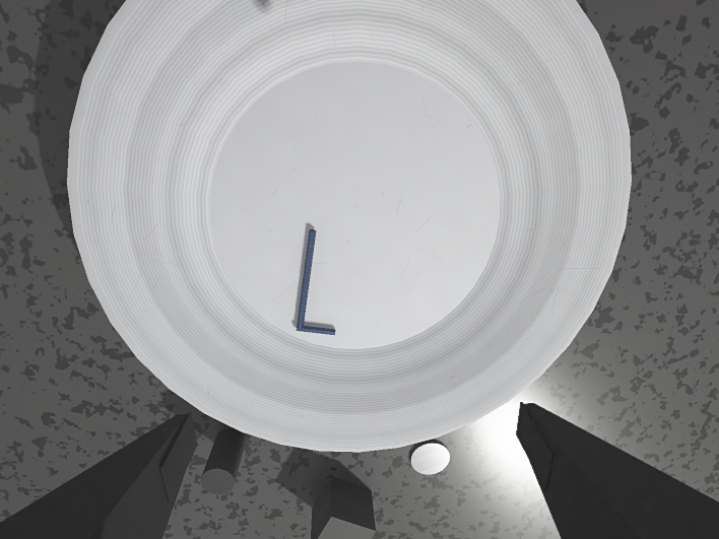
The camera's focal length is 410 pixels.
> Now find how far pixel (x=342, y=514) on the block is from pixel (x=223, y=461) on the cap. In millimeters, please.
75
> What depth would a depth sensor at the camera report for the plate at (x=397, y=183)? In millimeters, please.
196
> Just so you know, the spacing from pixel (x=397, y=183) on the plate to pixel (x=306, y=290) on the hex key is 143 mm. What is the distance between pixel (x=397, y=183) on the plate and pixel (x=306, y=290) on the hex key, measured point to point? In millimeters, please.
143
